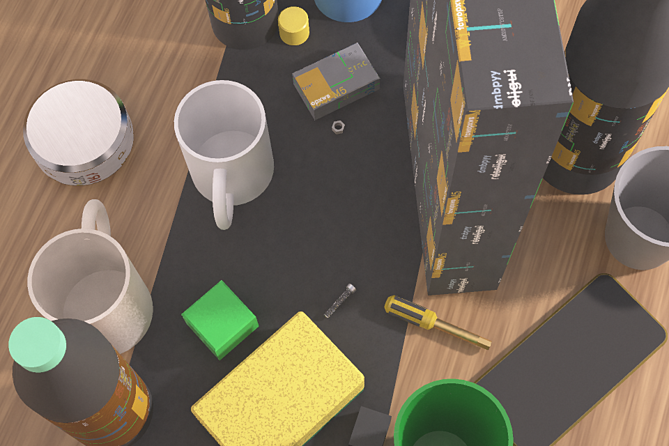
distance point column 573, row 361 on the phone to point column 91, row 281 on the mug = 380 mm
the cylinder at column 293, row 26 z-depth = 879 mm
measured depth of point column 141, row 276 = 824 mm
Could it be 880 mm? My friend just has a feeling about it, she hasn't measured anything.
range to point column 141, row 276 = 824 mm
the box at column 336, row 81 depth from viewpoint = 862 mm
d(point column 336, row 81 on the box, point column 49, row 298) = 291 mm
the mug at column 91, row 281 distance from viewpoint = 819 mm
